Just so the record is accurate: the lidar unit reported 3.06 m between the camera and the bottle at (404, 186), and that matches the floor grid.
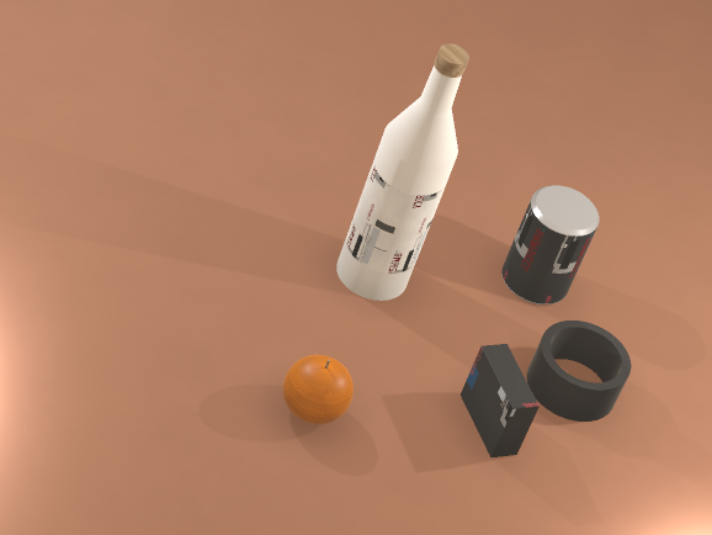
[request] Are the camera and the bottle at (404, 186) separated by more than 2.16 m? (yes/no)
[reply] yes
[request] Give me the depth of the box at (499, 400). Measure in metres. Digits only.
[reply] 3.01
